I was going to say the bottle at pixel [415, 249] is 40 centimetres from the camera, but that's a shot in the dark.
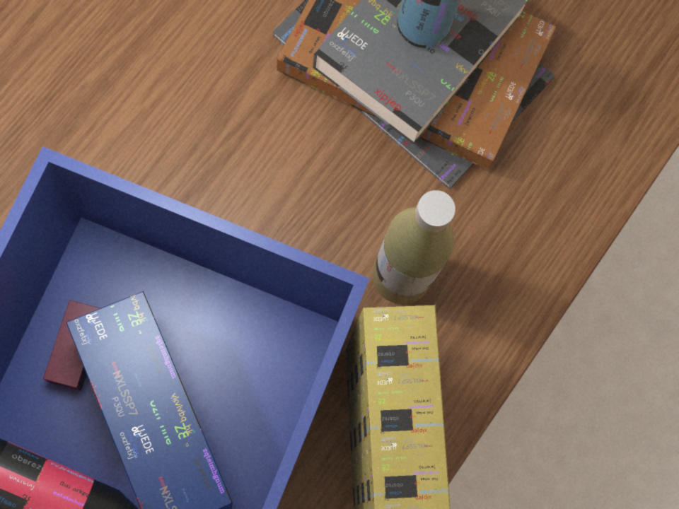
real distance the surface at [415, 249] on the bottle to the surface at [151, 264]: 29 centimetres
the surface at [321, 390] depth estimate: 89 centimetres
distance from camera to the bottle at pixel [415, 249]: 92 centimetres
